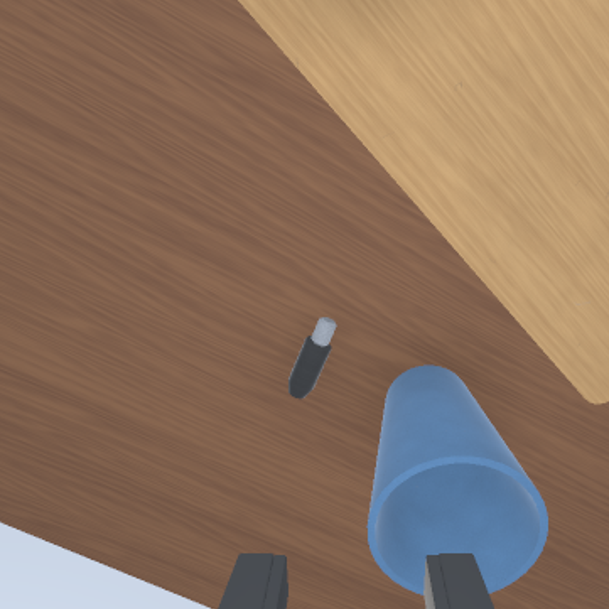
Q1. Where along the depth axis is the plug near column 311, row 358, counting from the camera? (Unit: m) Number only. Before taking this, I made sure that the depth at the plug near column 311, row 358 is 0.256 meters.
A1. 0.256

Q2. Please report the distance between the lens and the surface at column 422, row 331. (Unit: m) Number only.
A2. 0.259

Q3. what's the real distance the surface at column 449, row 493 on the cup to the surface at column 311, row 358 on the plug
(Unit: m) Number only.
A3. 0.096

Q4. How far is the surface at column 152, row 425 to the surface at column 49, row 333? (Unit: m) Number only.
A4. 0.075

